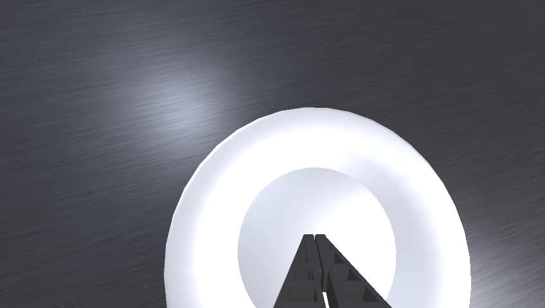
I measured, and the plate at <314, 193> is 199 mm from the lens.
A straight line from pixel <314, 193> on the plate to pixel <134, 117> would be 176 mm long.
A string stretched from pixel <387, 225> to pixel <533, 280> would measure 145 mm.
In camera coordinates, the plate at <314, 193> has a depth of 199 mm.
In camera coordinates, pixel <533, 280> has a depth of 205 mm.
